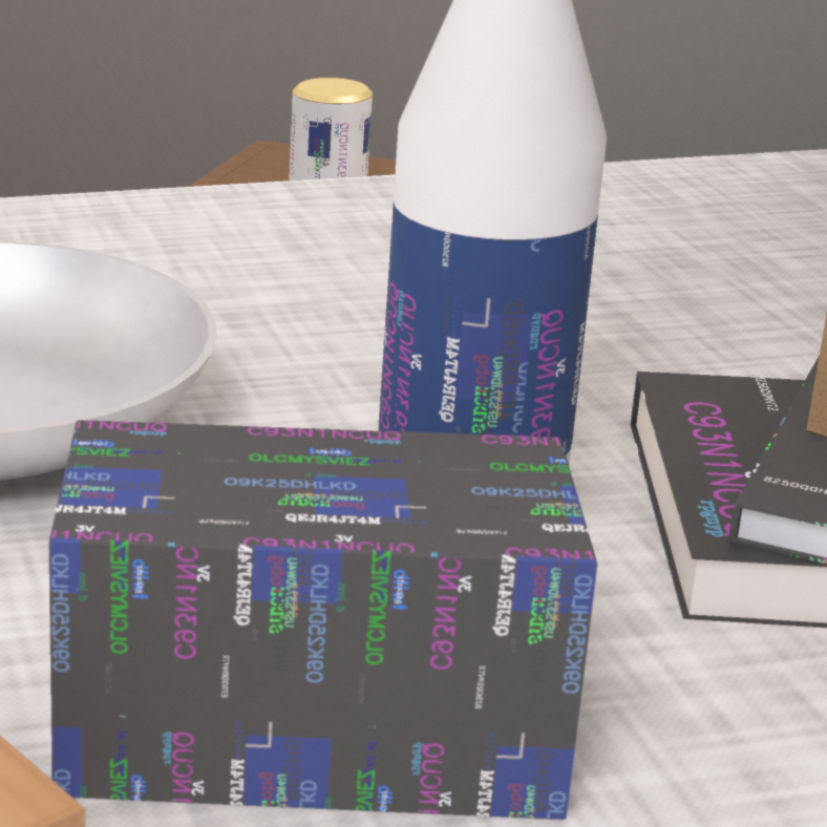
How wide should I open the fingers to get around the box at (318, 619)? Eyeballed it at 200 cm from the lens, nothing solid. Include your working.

Distance ≈ 47.4 cm
Edge pixels: (50, 605), (589, 630)
Size in pixels = √((589 - 50)² + (630 - 605)²) = 540 px
Focal length ≈ 1950 px
Actual size = distance · size in pixels / focal length = 47.4 · 540 / 1950 = 13.1 cm
